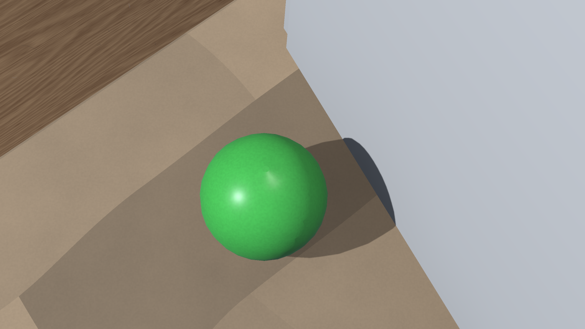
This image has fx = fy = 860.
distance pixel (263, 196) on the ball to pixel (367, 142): 5.2 cm
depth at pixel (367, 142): 30.1 cm
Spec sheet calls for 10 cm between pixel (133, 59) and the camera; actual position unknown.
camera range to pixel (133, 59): 108 cm
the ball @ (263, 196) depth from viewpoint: 26.7 cm
